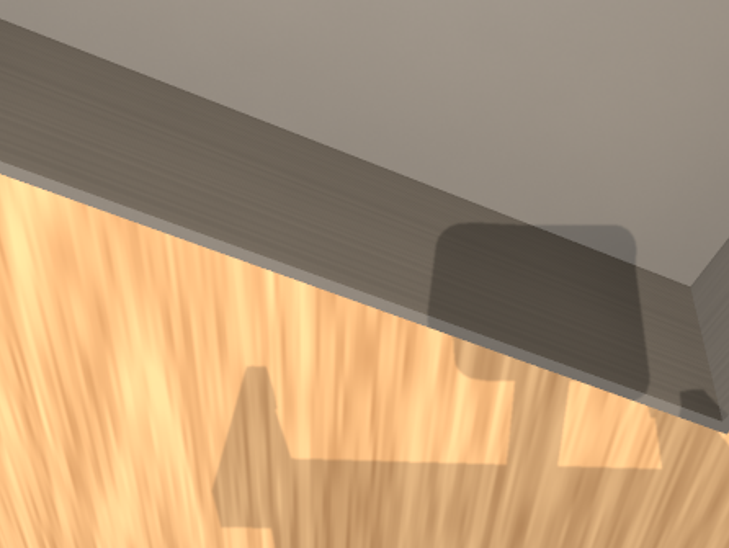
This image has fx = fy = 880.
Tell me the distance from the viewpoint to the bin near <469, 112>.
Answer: Along the camera's viewing axis, the bin near <469, 112> is 215 mm out.
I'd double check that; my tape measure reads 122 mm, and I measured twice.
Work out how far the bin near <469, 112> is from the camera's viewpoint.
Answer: The range from the camera to the bin near <469, 112> is 122 mm.
